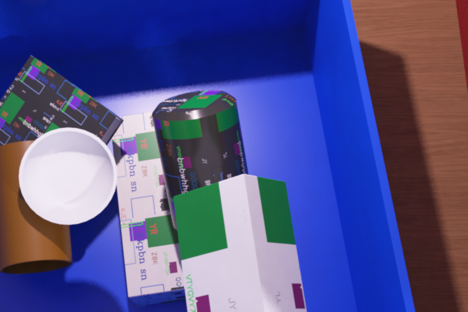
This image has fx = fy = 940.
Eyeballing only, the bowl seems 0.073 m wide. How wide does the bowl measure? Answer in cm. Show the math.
Depth: about 83.9 cm
Opposite edges: (33, 210), (102, 141)
Size in the image = sqrt((102 - 33)^2 + (210 - 141)^2) = 98 px
Actual size = depth * size in the image / focal length = 83.9 * 98 / 940 = 8.7 cm
